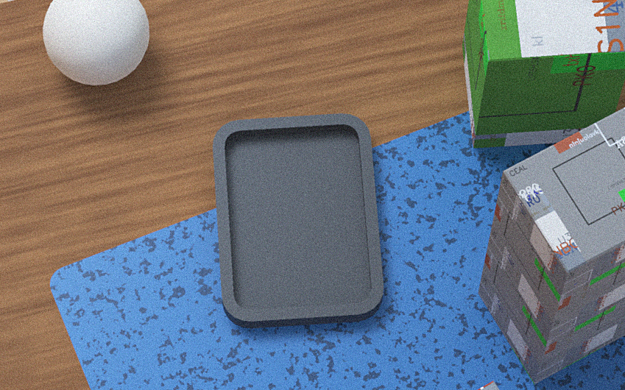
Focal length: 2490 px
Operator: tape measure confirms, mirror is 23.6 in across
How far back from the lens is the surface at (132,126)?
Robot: Depth: 52.6 in.
